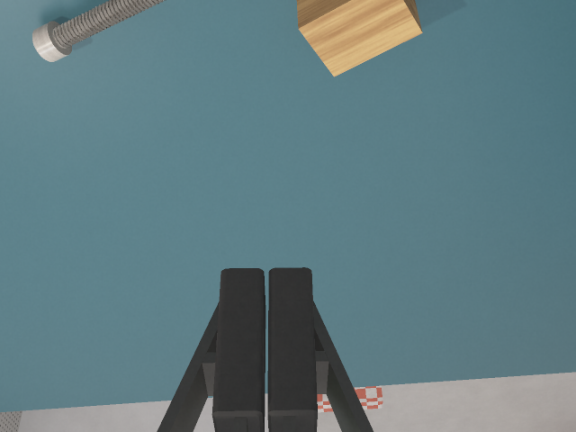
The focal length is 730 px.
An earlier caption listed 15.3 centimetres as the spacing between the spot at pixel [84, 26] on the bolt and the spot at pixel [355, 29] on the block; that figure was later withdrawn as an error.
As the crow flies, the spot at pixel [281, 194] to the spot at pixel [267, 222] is 2.6 centimetres.
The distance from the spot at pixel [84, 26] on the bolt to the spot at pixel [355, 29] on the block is 11.4 centimetres.
